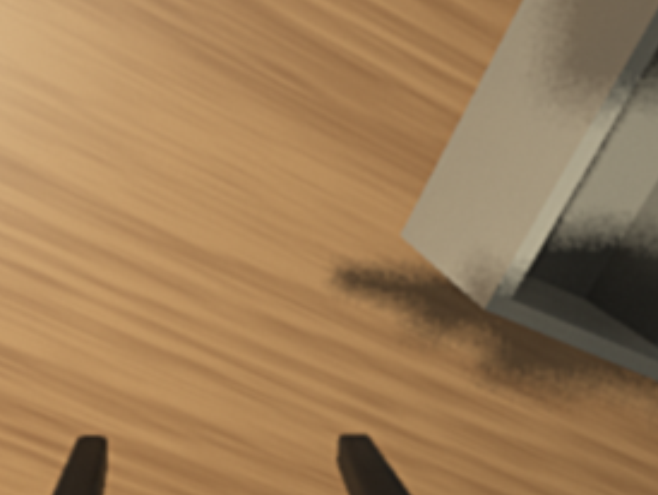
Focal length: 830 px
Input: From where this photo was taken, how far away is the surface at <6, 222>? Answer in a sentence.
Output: The depth is 312 millimeters.
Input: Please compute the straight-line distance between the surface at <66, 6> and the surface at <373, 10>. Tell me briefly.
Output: Straight line: 112 millimeters.
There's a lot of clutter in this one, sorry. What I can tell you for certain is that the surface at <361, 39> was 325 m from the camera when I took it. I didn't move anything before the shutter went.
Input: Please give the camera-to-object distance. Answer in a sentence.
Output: That 325 m doesn't fit this picture. I'd estimate 325 millimeters.
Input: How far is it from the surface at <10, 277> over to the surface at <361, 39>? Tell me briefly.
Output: 163 millimeters
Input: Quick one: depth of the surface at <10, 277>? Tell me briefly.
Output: 318 millimeters from the camera.
